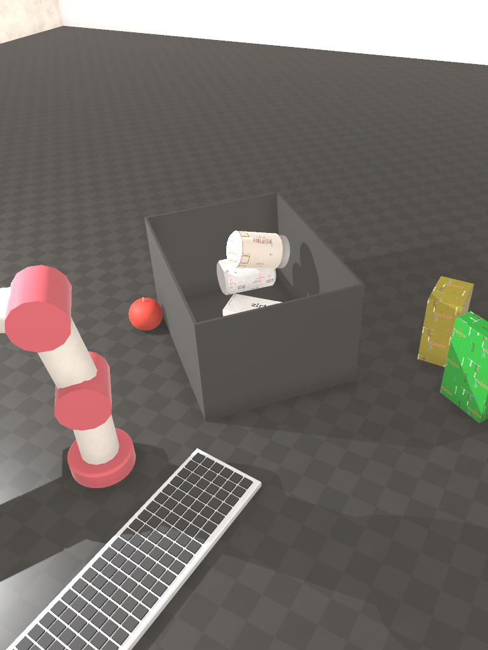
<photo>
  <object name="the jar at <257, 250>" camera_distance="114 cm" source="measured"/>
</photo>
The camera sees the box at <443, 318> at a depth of 109 cm.
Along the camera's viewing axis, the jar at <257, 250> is 114 cm out.
